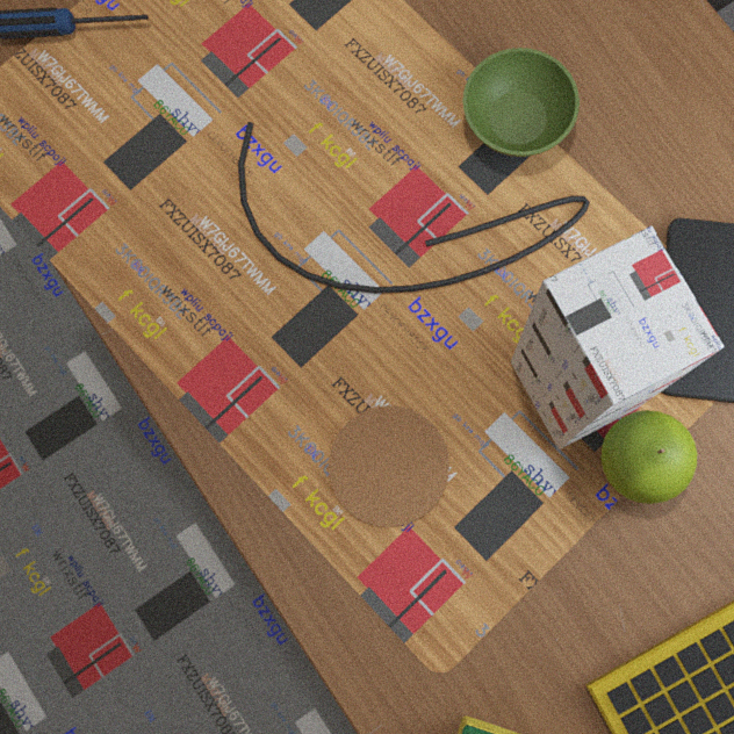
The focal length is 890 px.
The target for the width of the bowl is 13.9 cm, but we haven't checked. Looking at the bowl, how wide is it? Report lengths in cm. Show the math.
Distance from the camera ≈ 69.9 cm
Edge pixels: (463, 102), (578, 102)
Apparent size = 578 − 463 = 115 px
Physical size = distance from the camera × apparent size / focal length = 69.9 × 115 / 890 = 9.0 cm
